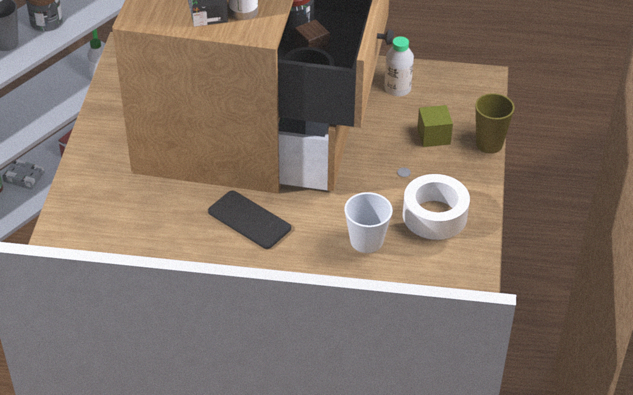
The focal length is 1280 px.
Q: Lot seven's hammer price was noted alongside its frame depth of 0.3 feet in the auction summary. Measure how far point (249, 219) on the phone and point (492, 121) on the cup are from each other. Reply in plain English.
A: In the real scene, point (249, 219) on the phone and point (492, 121) on the cup are separated by 1.6 feet, point to point.
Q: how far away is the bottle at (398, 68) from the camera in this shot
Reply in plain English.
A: Along the camera's viewing axis, the bottle at (398, 68) is 8.1 feet out.
